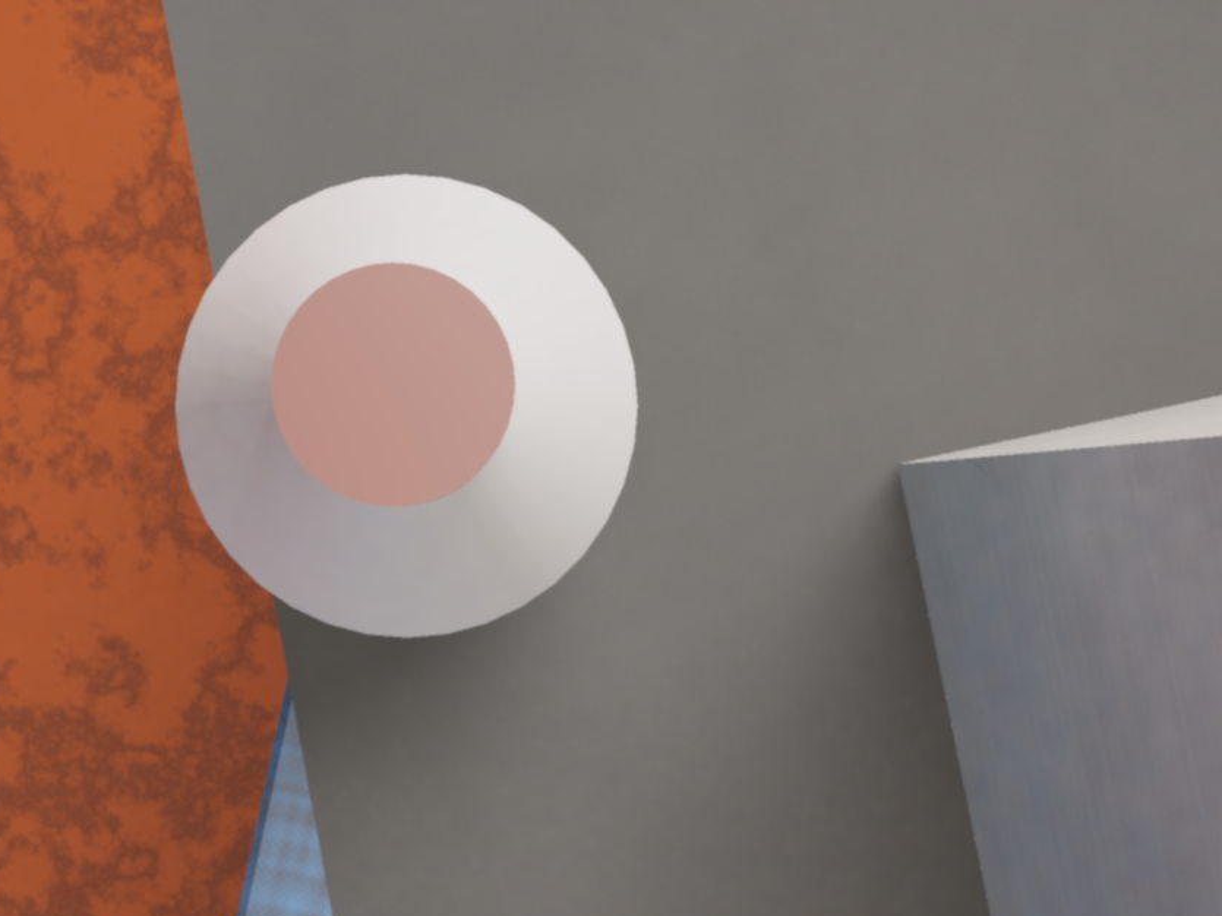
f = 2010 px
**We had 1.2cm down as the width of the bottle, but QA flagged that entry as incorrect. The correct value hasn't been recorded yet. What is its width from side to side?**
Looks like 6.9cm.

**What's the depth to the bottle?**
Depth: 24.6cm.

